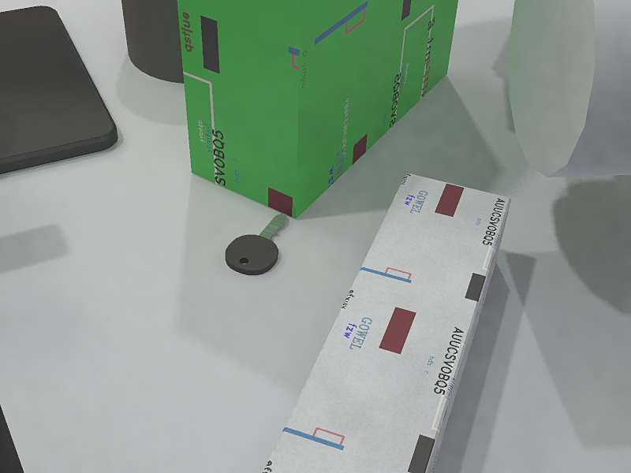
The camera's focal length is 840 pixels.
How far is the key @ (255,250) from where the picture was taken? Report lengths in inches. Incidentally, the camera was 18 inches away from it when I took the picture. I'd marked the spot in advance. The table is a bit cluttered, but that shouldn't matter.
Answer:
18 inches
